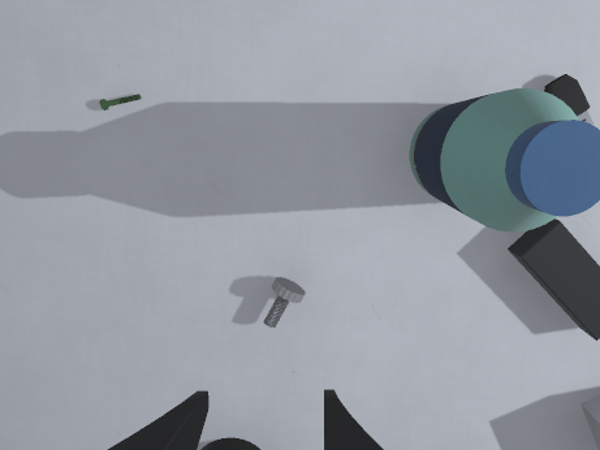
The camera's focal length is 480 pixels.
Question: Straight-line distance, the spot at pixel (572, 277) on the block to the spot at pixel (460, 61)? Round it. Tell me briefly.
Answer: About 14cm, straight-line.

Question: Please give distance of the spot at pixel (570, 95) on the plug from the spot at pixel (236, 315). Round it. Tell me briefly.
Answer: About 23cm.

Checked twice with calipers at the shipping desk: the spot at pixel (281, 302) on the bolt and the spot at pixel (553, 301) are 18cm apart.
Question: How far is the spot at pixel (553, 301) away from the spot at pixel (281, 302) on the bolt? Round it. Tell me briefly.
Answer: It comes to 18cm.

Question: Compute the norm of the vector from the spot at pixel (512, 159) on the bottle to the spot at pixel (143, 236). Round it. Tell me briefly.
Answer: It comes to 23cm.

